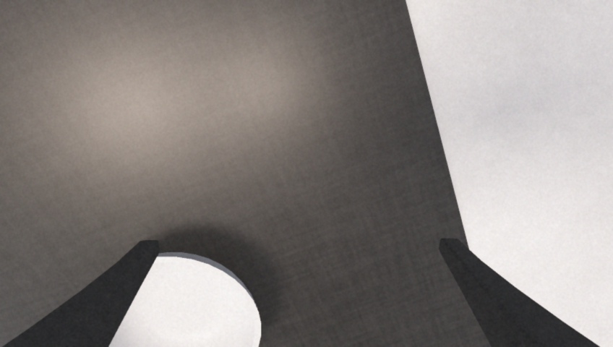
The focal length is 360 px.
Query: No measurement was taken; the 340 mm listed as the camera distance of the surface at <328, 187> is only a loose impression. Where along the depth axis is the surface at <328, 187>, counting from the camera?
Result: 183 mm
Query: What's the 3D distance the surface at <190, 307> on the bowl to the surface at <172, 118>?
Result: 104 mm
